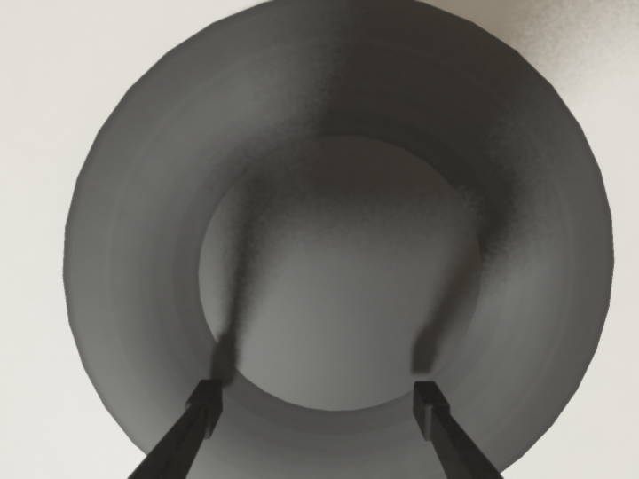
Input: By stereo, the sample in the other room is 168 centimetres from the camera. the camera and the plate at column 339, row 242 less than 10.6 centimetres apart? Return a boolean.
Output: false
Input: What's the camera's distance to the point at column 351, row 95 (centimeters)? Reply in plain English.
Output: Relative to the camera, the point at column 351, row 95 sits at a depth of 12.1 centimetres.
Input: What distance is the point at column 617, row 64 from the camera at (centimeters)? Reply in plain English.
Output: Seen from the camera, the point at column 617, row 64 lies at a depth of 13.2 centimetres.
